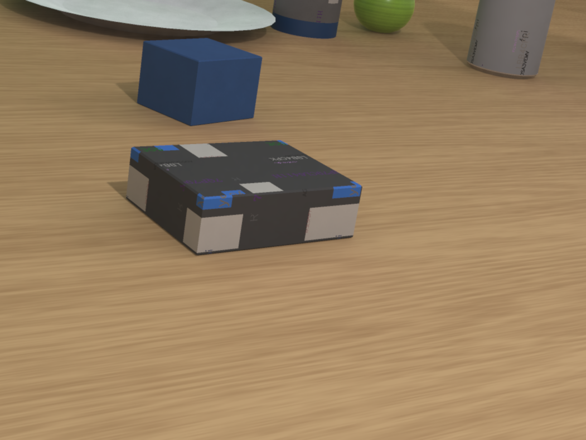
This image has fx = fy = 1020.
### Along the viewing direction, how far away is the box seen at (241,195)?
Around 0.439 m.

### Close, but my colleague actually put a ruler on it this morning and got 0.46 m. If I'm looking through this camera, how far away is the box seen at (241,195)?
The camera is 0.46 m from the box seen at (241,195).

